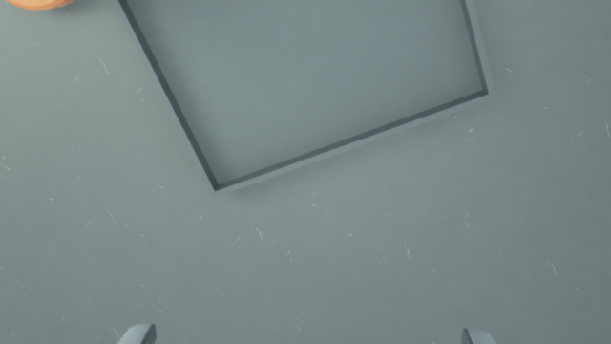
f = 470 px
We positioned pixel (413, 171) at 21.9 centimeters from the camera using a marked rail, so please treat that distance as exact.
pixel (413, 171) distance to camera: 21.9 centimeters
